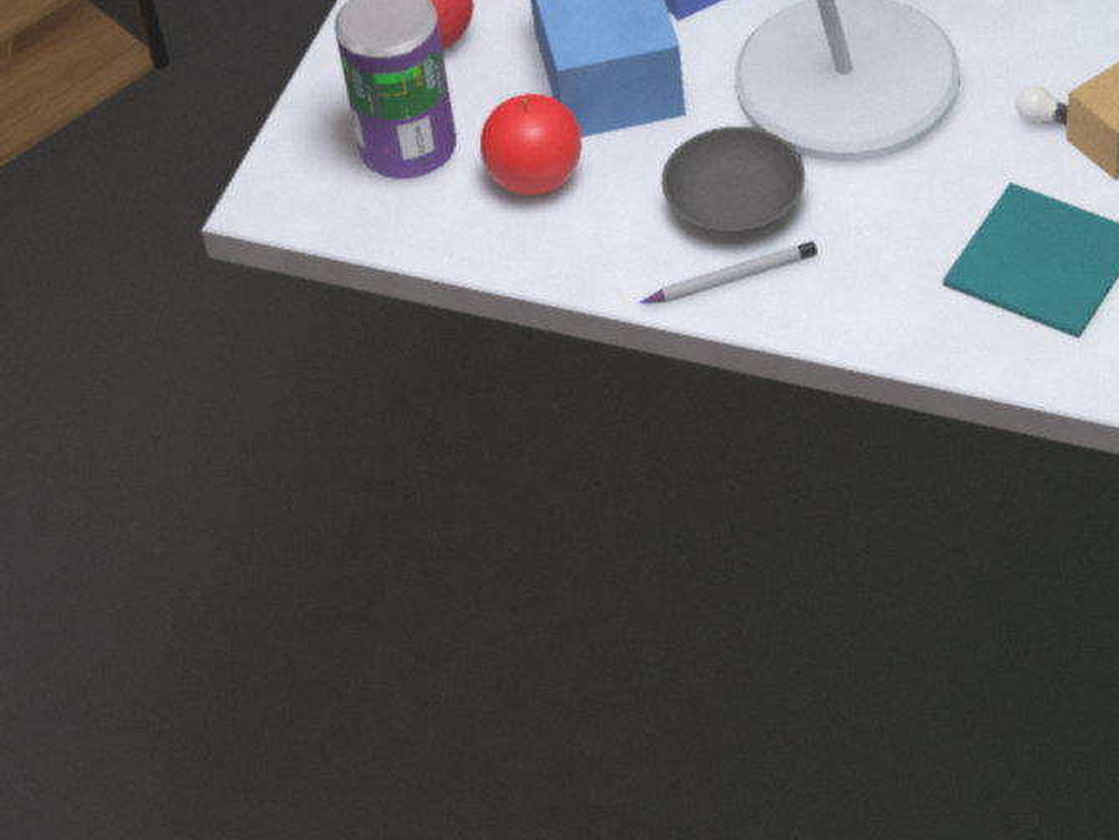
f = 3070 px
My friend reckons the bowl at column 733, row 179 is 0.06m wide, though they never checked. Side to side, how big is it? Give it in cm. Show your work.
Distance from the camera ≈ 201.1 cm
Edge pixels: (661, 179), (805, 179)
Apparent size = 805 - 661 = 144 px
Real size = distance from the camera · apparent size / focal length = 201.1 · 144 / 3070 = 9.4 cm
